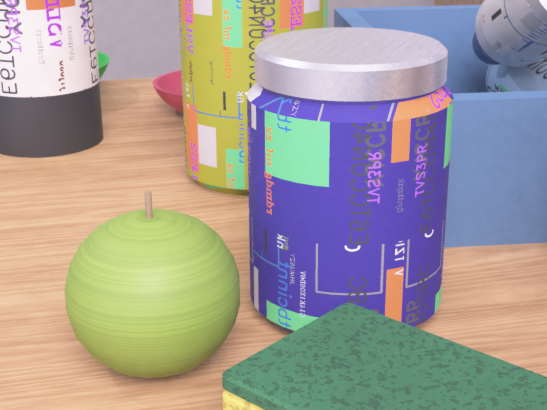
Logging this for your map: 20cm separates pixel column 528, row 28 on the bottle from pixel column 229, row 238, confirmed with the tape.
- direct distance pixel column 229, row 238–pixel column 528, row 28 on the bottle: 20cm
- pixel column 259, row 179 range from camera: 37.3cm
